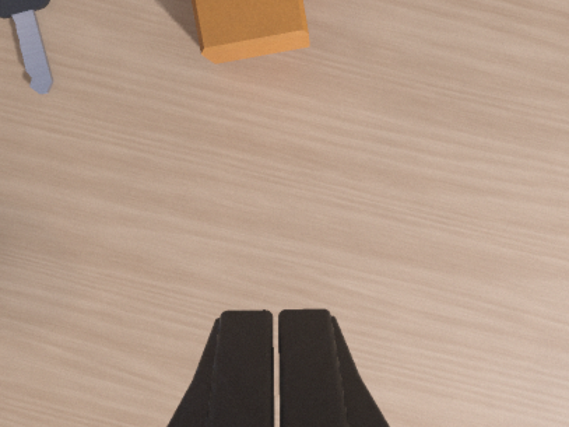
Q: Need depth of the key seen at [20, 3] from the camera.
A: It's about 21.5 centimetres away.
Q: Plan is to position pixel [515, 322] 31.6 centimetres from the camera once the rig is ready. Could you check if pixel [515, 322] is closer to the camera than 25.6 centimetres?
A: yep
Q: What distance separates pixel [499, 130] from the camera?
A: About 21.6 centimetres from the camera.
